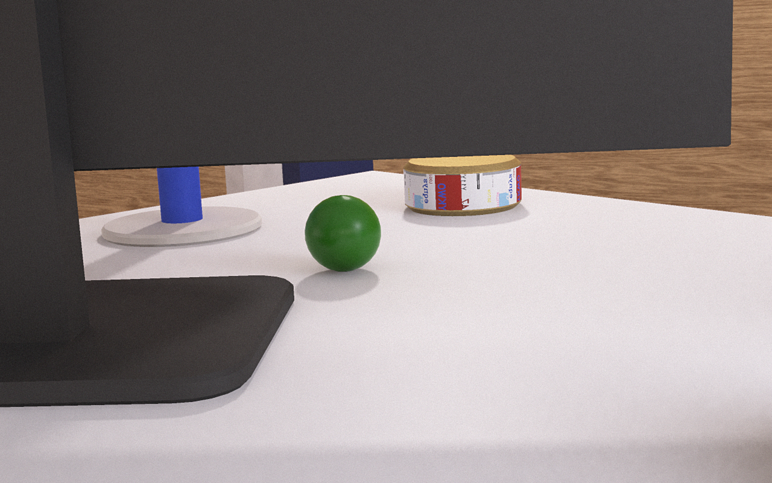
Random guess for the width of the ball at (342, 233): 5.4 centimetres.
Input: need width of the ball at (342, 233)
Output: It's about 4.2 centimetres across.
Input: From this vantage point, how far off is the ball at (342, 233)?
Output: It's roughly 59.9 centimetres from the lens.
